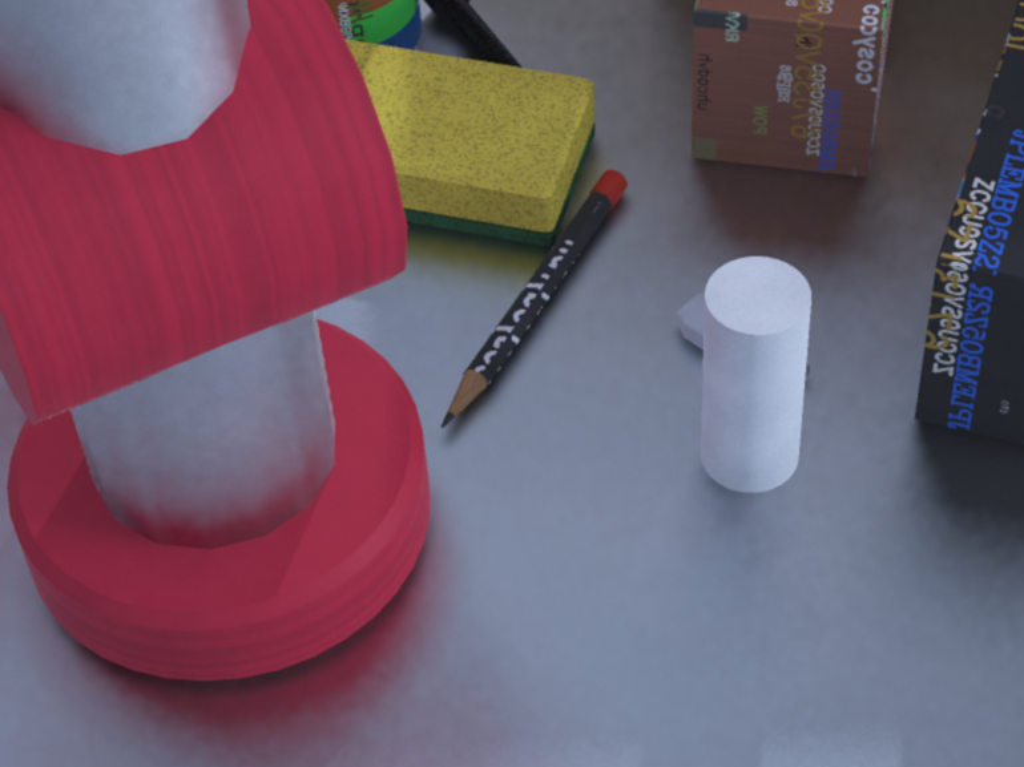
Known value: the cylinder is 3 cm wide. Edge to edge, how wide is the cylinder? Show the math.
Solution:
Physical size = 3.0 cm (from the question)
There's nothing to calculate: the width is 3.0 cm.
